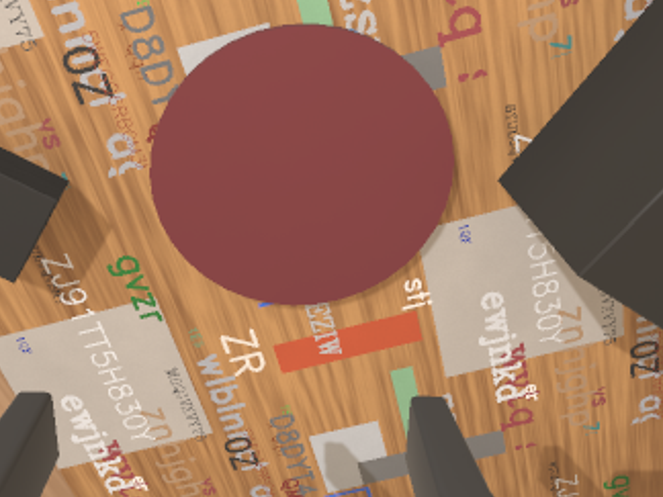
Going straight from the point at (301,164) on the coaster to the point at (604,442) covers 190 millimeters.
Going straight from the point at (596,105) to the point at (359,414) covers 152 millimeters.
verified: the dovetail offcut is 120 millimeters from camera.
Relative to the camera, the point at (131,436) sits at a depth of 272 millimeters.
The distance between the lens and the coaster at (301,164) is 215 millimeters.
